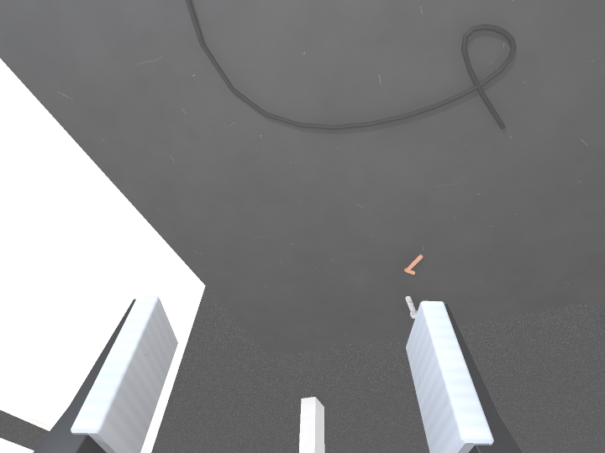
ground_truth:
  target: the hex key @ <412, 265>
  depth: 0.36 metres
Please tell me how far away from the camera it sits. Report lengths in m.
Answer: The hex key @ <412, 265> is at a depth of 0.36 metres.
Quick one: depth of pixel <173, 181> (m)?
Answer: Seen from the camera, pixel <173, 181> lies at a depth of 0.307 metres.
